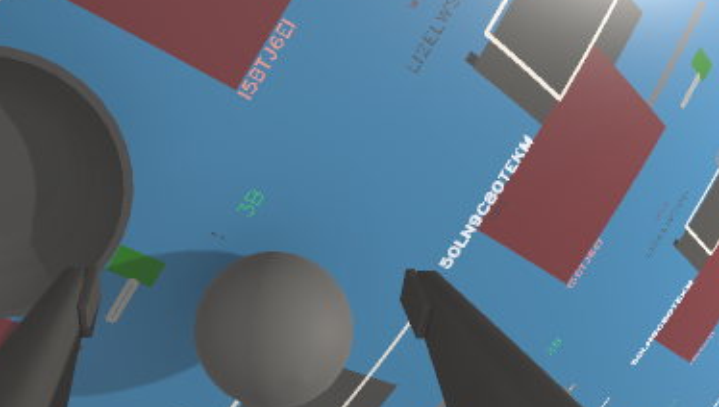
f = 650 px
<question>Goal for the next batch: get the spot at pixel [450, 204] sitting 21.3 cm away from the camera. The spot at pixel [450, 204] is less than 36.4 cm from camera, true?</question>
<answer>Yes</answer>
